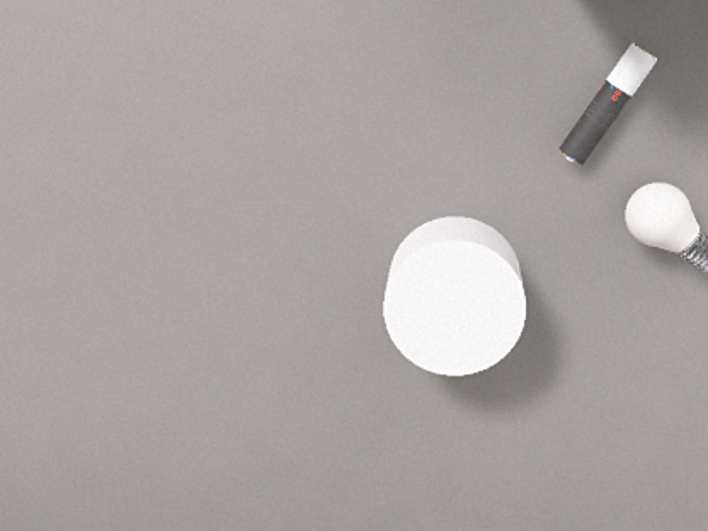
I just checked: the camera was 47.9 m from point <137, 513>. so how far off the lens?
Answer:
It looks closer to 47.9 centimeters, so I'd double-check that 47.9 m.
